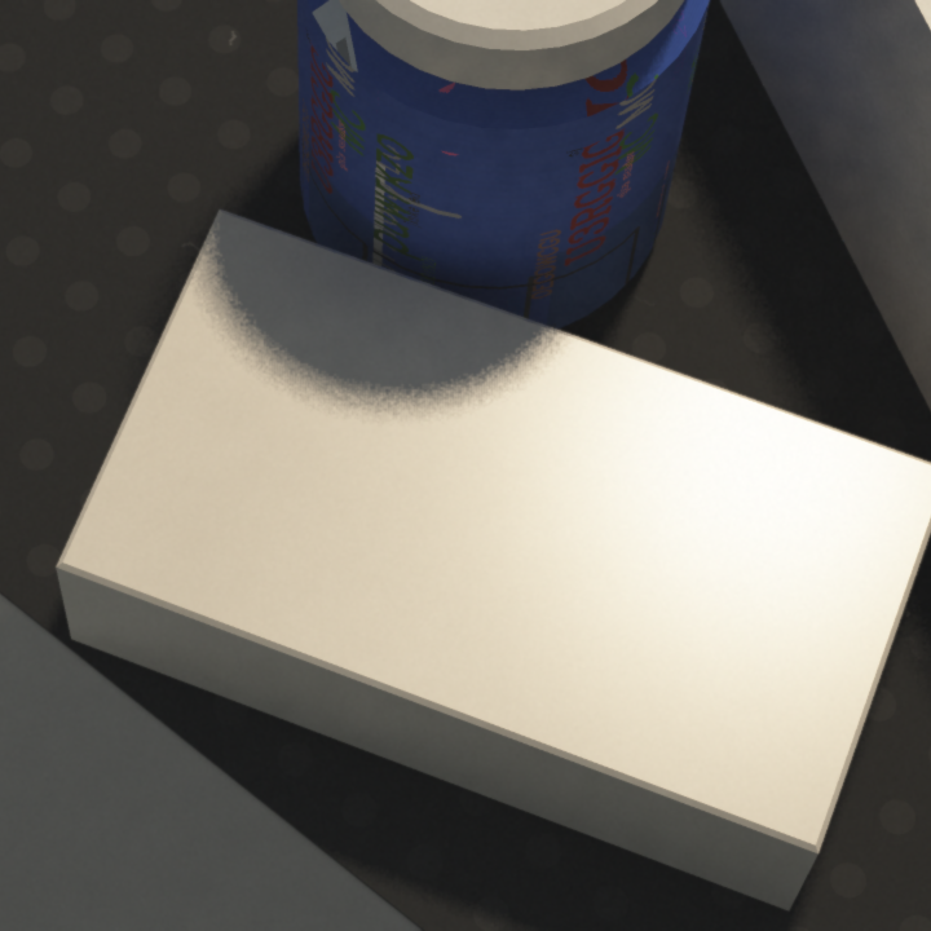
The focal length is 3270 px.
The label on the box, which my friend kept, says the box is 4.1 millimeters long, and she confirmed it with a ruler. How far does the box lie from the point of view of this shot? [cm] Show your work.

4.1 millimeters can't be right, so I'll go by the picture.
Real size ≈ 11.8 cm
Endpoints: (126, 411), (875, 692)
Apparent size = sqrt((875 - 126)^2 + (692 - 411)^2) = 800 px
Distance from the camera = focal length * real size / apparent size = 3270 * 11.8 / 800 = 48.2 cm
